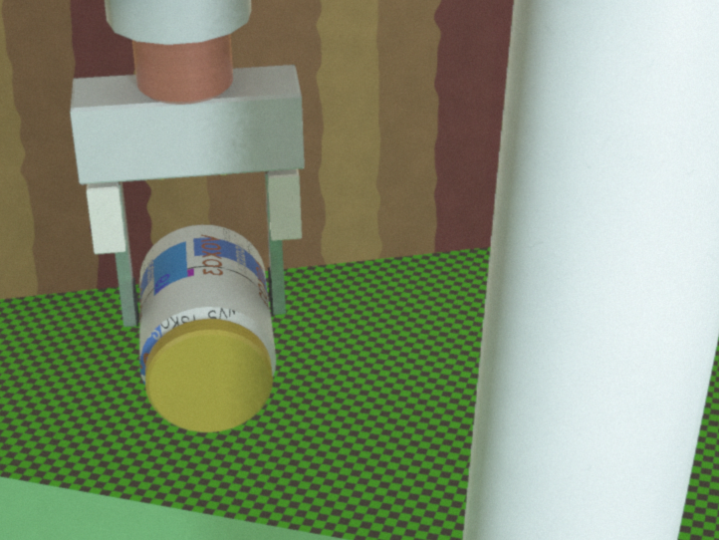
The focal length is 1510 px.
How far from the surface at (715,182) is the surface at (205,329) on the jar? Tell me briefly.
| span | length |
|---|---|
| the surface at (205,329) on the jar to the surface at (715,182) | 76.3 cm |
Based on your figure, 76.3 cm.
